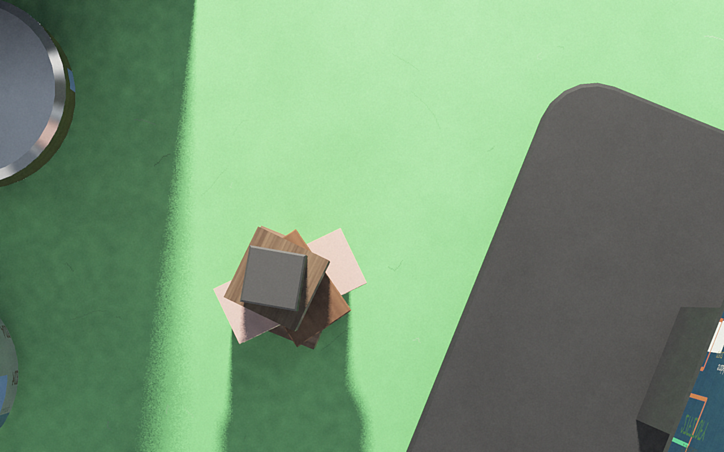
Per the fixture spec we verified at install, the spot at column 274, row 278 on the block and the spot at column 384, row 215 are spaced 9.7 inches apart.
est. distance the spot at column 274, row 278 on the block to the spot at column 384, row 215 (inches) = 9.7
